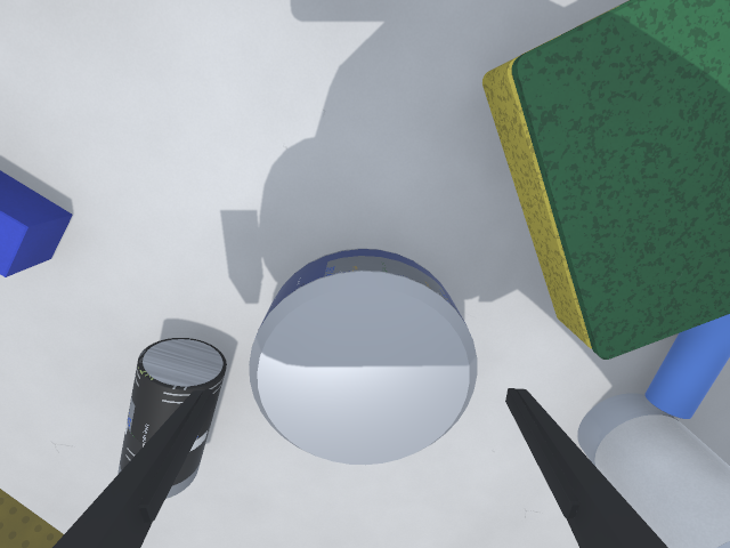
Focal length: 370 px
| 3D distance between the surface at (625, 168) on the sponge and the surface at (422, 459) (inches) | 6.3 |
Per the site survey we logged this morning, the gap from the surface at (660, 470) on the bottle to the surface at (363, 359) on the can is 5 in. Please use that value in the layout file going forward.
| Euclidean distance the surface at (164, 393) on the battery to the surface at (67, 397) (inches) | 3.1 |
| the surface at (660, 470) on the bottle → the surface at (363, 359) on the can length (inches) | 5 |
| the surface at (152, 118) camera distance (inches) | 5.3 |
